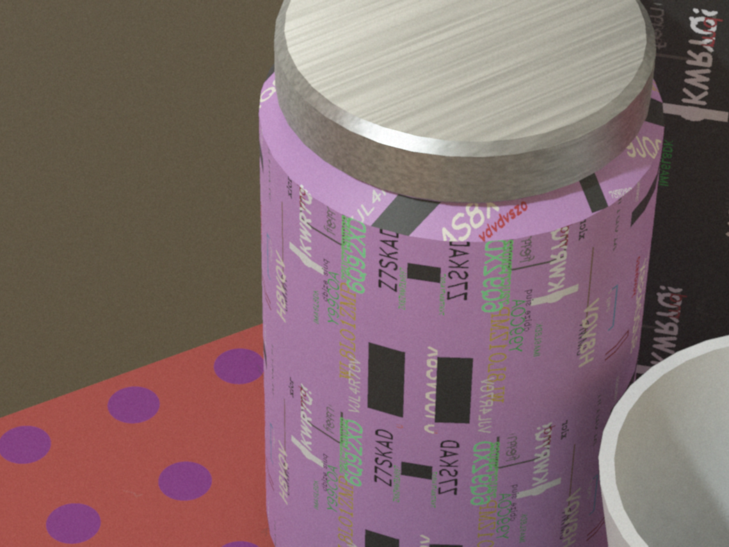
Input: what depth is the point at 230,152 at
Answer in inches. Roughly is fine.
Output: 42 inches
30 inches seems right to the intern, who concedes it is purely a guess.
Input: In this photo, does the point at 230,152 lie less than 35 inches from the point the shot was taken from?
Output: no
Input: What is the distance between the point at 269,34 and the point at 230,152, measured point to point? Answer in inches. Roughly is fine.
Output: 2 inches
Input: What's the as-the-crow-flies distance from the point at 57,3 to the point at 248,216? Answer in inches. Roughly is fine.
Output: 6 inches
